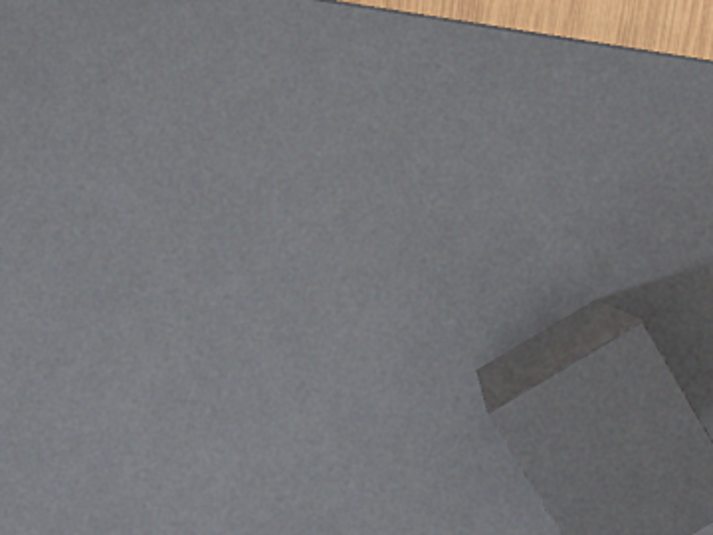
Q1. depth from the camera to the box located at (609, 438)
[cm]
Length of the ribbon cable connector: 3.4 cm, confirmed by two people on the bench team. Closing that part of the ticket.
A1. 29.2 cm

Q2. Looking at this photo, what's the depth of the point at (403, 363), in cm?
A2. 39.3 cm

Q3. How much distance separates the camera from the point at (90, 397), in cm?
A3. 40.6 cm

